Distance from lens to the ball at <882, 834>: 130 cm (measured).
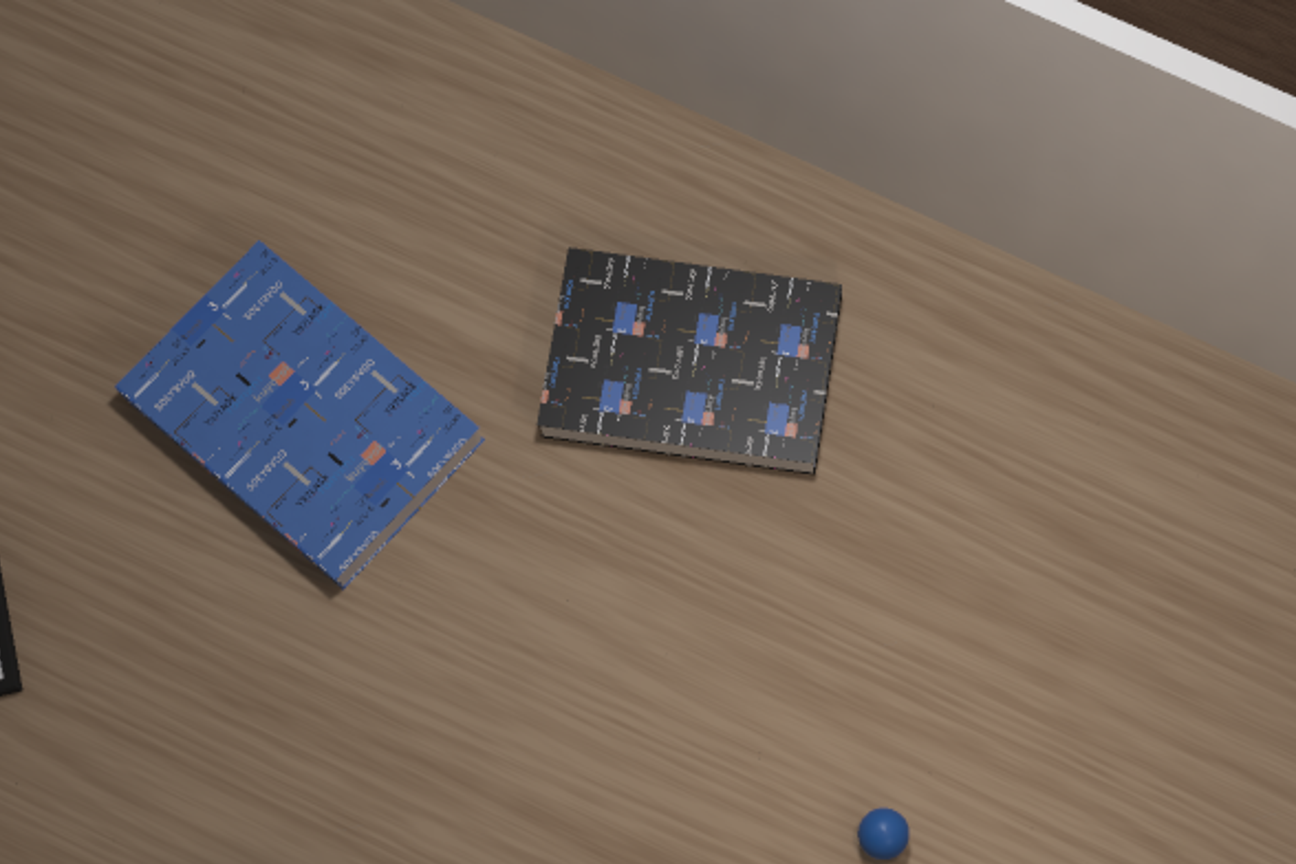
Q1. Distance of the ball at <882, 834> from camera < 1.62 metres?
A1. yes

